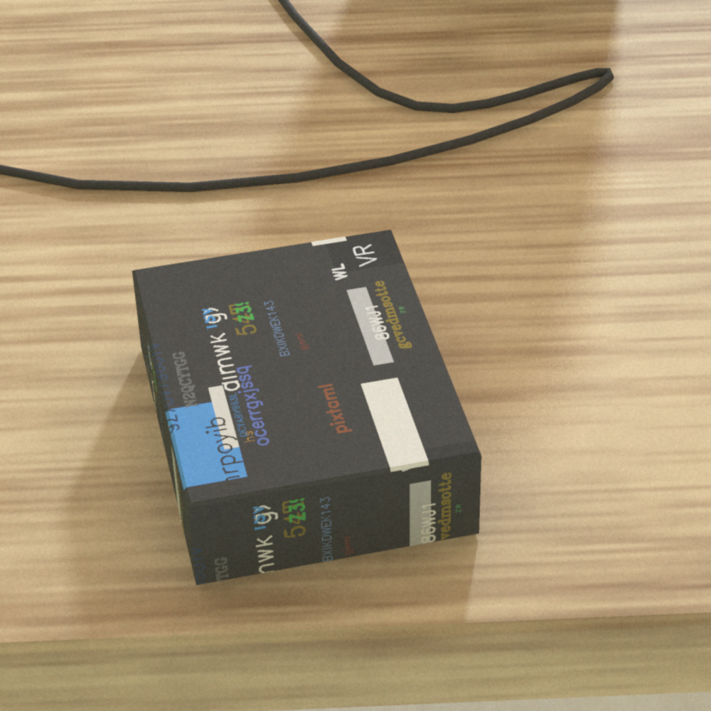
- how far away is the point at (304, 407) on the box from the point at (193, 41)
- Around 22 cm
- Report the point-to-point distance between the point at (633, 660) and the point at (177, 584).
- Around 12 cm
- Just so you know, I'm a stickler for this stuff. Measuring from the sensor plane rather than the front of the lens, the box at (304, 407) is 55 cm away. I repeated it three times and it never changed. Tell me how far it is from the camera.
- 55 cm
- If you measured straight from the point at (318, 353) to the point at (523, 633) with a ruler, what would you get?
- Around 10 cm
